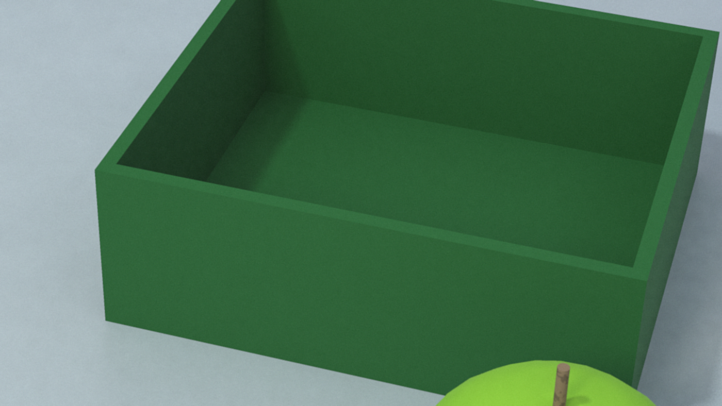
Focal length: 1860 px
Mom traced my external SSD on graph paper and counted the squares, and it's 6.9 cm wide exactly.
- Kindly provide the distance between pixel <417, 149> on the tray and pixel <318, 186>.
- Estimated: 3.4 cm.
